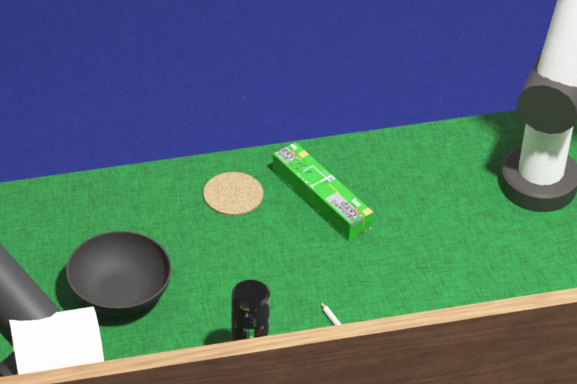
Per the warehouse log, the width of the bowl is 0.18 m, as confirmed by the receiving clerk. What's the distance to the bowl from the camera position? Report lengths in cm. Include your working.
Real size ≈ 18.0 cm, as given
Endpoints: (66, 273), (171, 273)
Size in the image = 171 - 66 = 105 px
Focal length ≈ 1780 px
Depth = focal length × real size / size in the image = 1780 × 18.0 / 105 = 305.1 cm
